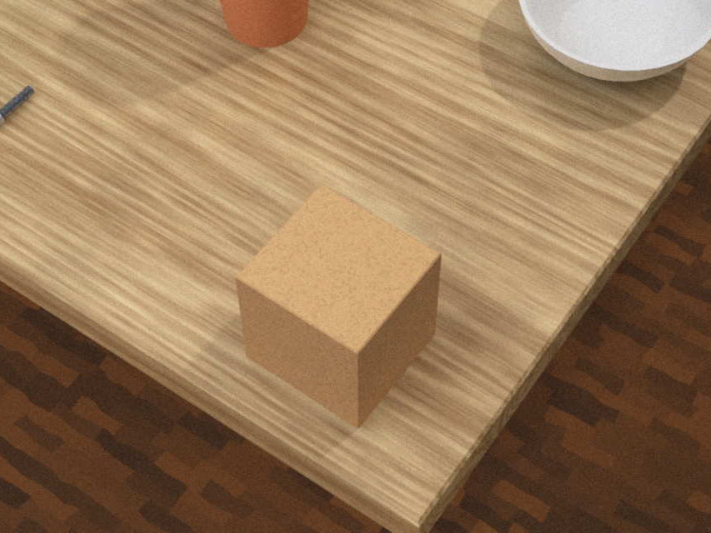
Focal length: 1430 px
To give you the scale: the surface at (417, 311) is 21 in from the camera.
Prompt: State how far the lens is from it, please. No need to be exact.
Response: Depth: 21 in.

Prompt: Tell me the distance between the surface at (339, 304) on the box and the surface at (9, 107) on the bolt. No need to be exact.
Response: I get 8 in.

